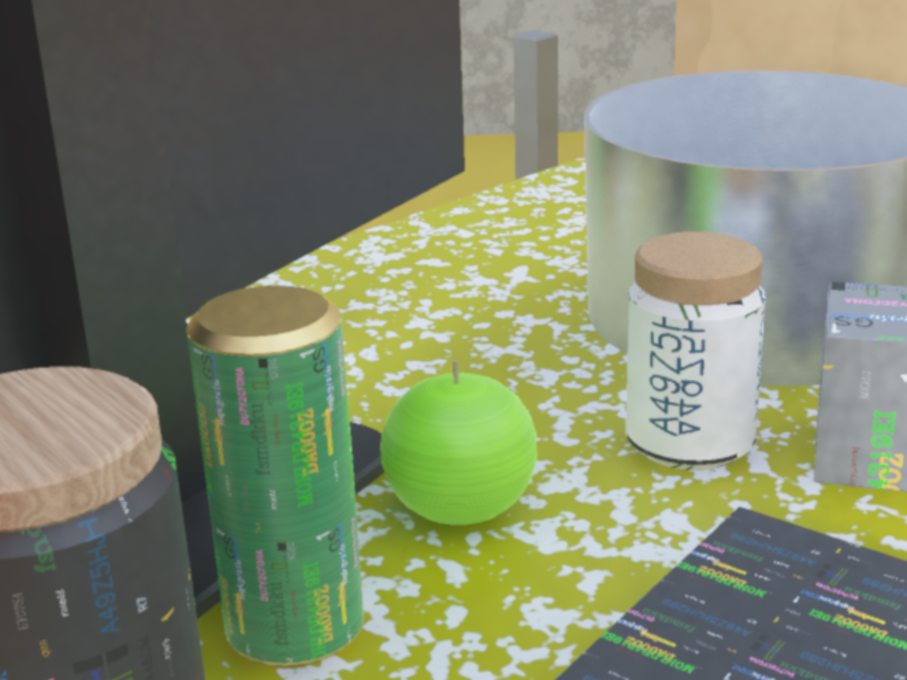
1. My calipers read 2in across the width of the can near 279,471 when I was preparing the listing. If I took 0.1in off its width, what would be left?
1.9in
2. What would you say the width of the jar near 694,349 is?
2.3in
